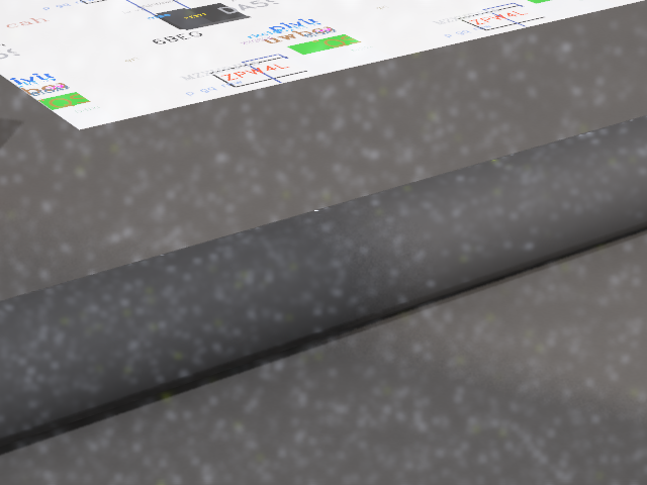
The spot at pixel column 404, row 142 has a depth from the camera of 0.41 m.
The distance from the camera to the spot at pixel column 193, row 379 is 0.29 m.
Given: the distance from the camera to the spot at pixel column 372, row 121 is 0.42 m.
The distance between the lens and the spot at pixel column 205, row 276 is 0.29 m.
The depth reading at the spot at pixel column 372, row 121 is 0.42 m.
